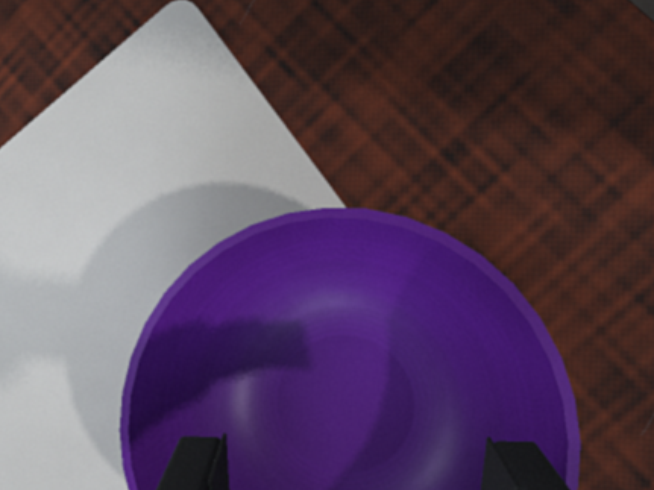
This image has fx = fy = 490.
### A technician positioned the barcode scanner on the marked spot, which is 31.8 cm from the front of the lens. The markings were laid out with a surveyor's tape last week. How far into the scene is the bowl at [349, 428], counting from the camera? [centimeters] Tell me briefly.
I'd estimate 18.3 cm.

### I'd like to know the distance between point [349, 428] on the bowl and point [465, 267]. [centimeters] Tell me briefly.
approx 7.9 cm

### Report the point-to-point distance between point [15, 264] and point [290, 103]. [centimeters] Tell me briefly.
It comes to 14 cm.

